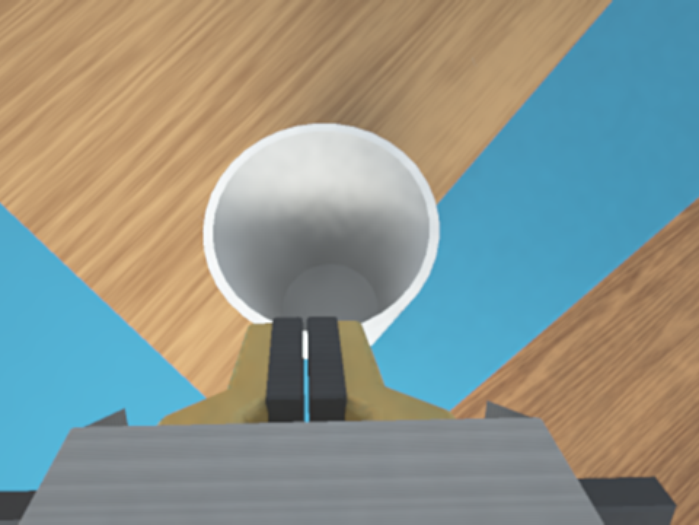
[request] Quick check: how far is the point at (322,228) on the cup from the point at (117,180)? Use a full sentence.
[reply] The vector from the point at (322,228) on the cup to the point at (117,180) has a length of 13.8 cm.
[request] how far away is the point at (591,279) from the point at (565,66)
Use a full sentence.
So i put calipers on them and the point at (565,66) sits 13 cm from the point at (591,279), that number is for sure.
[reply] A string stretched from the point at (565,66) to the point at (591,279) would measure 13 cm.
